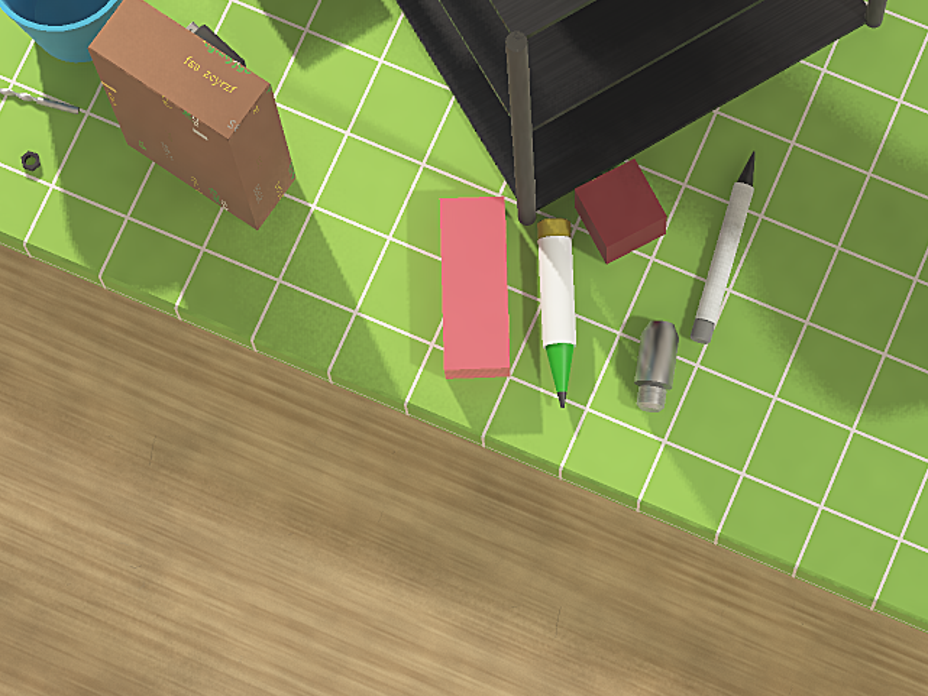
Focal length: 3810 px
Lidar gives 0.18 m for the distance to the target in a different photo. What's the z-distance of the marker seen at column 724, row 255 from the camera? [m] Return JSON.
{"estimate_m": 2.12}
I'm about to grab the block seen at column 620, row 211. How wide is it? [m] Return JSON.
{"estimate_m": 0.04}
